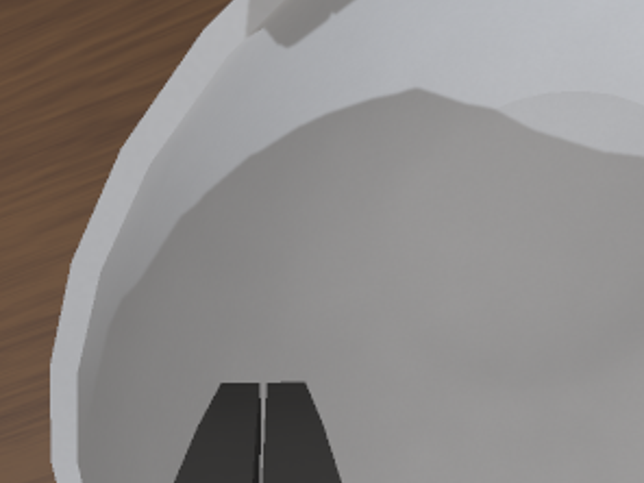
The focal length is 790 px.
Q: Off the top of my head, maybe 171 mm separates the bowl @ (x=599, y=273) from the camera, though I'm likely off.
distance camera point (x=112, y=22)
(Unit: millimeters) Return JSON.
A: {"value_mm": 128}
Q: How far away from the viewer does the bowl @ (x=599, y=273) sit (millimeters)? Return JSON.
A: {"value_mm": 151}
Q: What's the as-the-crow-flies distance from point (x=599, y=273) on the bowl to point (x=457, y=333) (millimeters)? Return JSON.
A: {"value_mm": 29}
